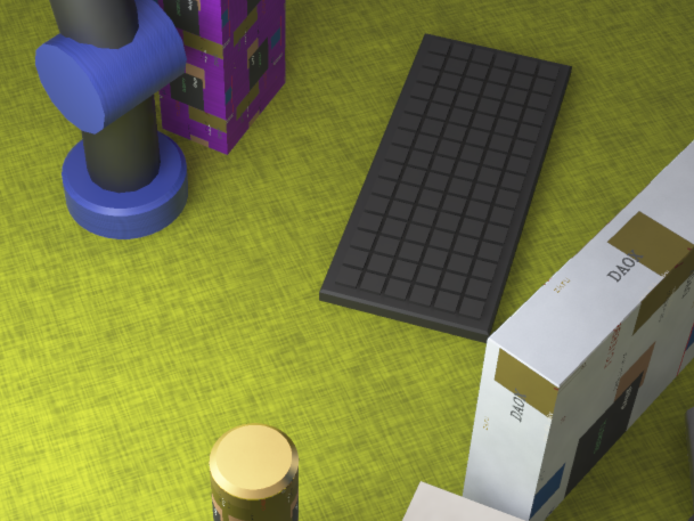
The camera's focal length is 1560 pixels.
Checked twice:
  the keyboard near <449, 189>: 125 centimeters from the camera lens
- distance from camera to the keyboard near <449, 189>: 125 centimeters
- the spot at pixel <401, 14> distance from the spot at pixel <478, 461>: 51.5 centimeters
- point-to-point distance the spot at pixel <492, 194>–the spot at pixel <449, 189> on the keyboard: 3.5 centimeters
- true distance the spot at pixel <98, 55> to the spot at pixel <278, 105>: 25.7 centimeters
